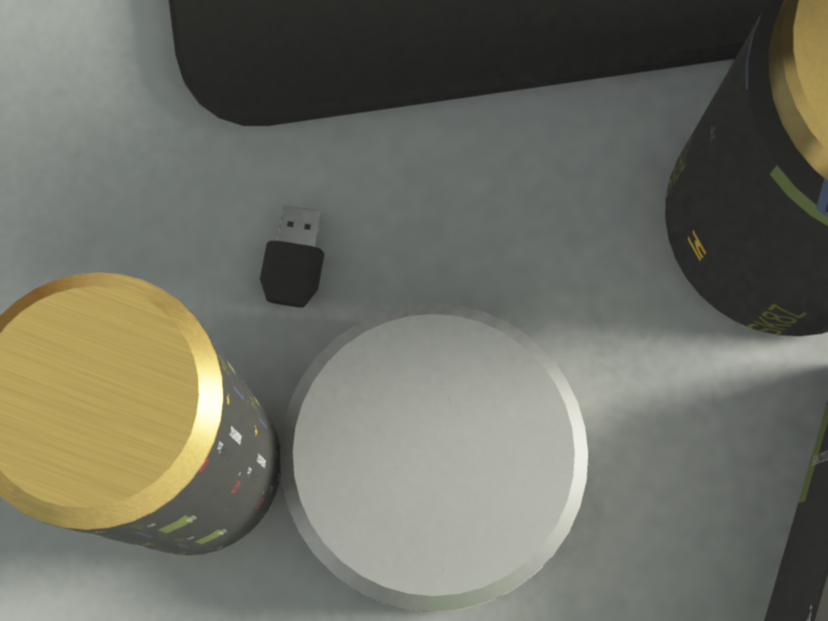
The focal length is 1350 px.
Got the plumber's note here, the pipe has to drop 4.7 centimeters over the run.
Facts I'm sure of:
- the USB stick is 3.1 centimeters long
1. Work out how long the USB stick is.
3.1 centimeters
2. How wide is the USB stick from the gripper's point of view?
1.8 centimeters
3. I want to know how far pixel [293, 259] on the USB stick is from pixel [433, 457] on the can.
8 centimeters
